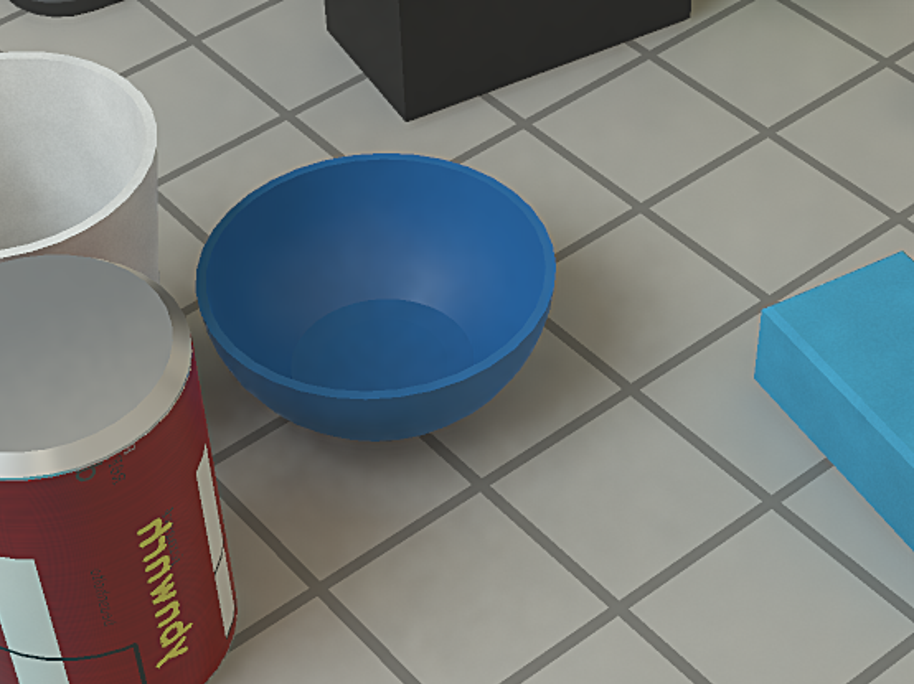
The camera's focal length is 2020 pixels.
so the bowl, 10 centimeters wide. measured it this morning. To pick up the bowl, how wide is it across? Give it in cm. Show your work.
True size ≈ 10.0 cm (as stated)
Answer: 10.0 cm
